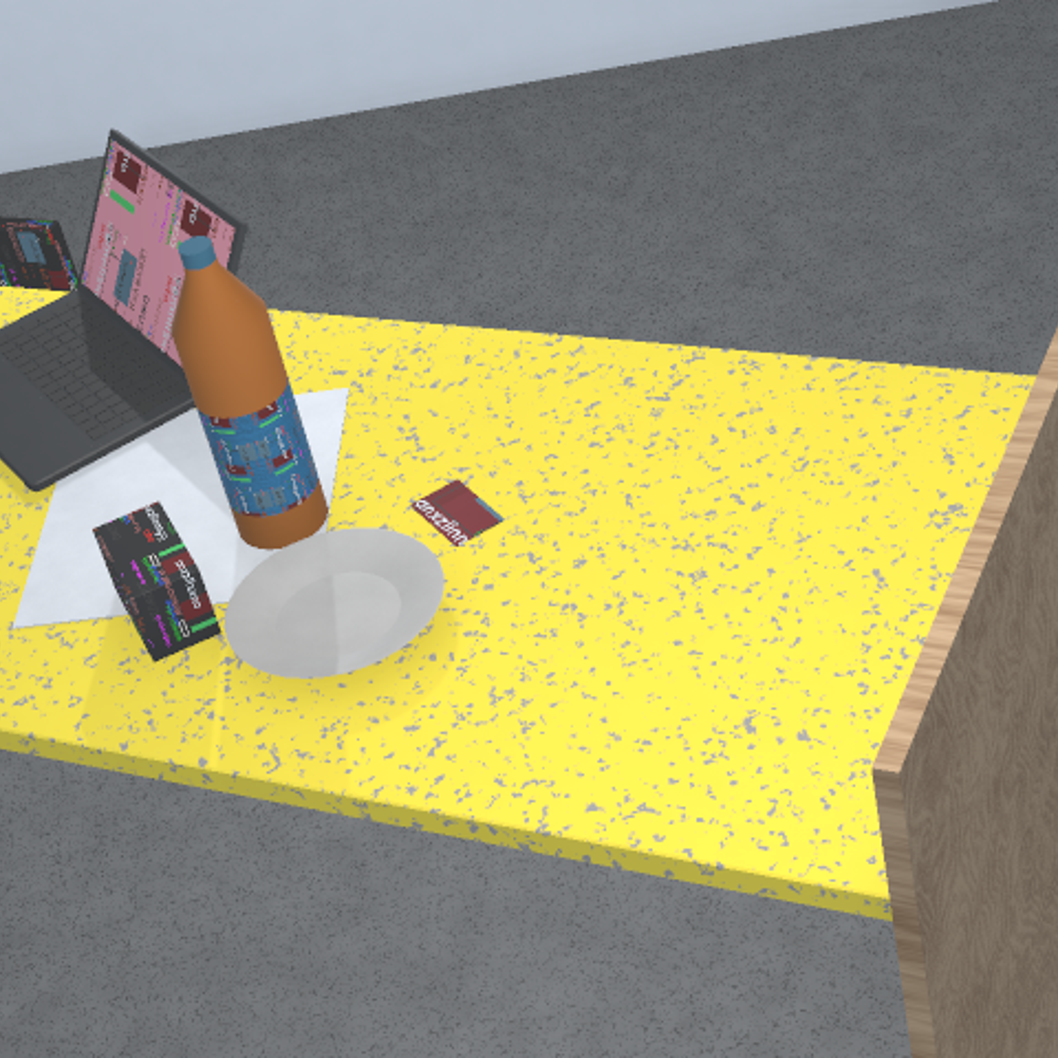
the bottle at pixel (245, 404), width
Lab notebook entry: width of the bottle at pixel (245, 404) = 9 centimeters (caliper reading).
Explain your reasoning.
Actual size ≈ 9.0 cm (from the question)
There's nothing to calculate: the width is 9.0 cm.
